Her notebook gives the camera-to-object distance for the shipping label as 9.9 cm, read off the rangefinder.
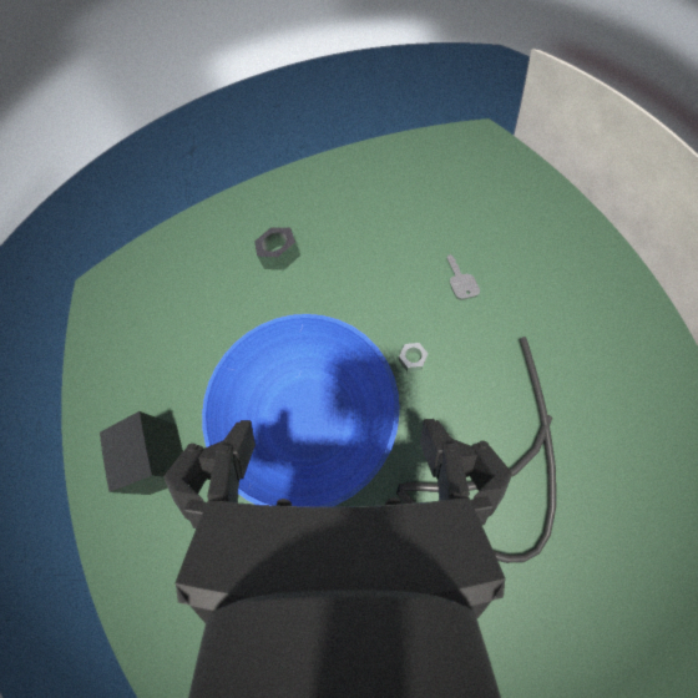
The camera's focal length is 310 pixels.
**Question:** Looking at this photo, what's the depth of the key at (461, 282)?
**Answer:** I'd say 26.3 cm.

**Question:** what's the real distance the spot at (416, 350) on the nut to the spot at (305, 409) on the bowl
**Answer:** Approximately 9.6 cm.

